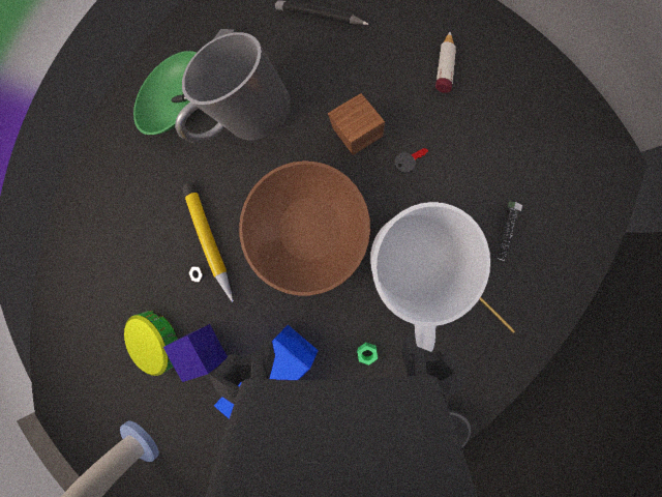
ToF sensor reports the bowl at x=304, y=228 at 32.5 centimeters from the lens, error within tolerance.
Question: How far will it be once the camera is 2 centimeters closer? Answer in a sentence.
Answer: That comes to 30.5 centimeters.

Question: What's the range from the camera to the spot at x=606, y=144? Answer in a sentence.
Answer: The depth of the spot at x=606, y=144 is 25.7 centimeters.

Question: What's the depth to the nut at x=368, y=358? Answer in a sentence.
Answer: Seen from the camera, the nut at x=368, y=358 lies at a depth of 31.9 centimeters.

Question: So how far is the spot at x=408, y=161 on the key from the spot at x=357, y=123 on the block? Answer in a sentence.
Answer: Measured point to point, the spot at x=408, y=161 on the key and the spot at x=357, y=123 on the block are 8 centimeters apart.

